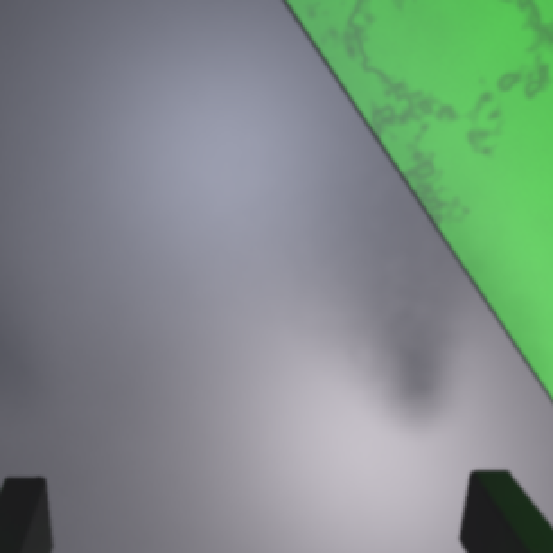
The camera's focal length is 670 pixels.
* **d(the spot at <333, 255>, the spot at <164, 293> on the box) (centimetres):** 3
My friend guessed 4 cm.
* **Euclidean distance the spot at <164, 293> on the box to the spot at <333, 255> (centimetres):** 3
